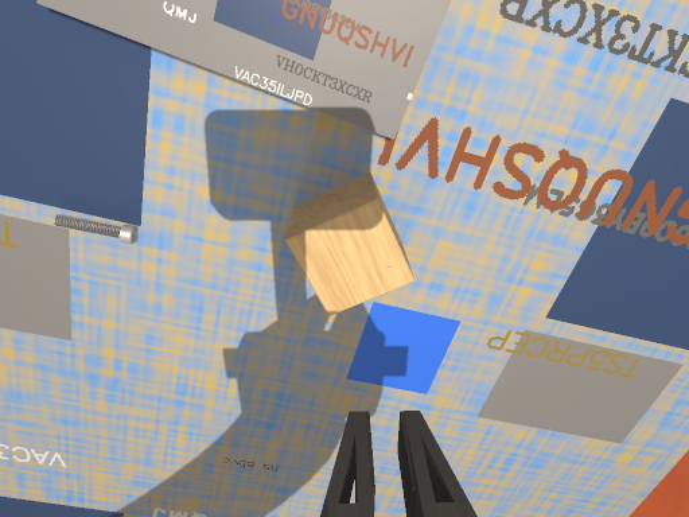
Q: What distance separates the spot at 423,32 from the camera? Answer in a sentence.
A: I'd estimate 17.7 cm.
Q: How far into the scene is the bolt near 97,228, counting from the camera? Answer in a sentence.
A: Its depth is about 21.6 cm.
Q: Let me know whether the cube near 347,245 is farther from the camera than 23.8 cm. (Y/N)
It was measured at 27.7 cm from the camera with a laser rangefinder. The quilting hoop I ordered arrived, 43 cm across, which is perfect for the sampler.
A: Y
